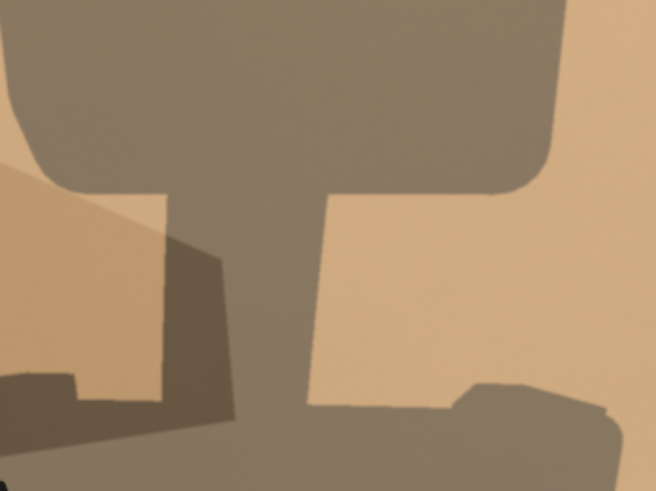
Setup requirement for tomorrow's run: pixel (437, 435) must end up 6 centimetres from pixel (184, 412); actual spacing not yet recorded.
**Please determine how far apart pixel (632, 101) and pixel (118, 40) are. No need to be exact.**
Roughly 5 centimetres.

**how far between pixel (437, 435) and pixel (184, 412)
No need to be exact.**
Roughly 3 centimetres.

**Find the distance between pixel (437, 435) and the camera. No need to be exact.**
Roughly 12 centimetres.

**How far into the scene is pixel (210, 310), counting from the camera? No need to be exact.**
Roughly 12 centimetres.

